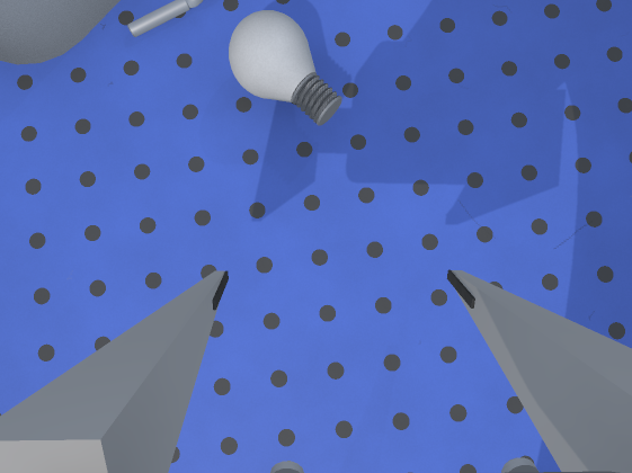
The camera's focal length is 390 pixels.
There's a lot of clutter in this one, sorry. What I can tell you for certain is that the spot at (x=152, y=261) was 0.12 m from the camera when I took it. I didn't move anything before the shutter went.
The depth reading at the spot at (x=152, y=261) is 0.12 m.
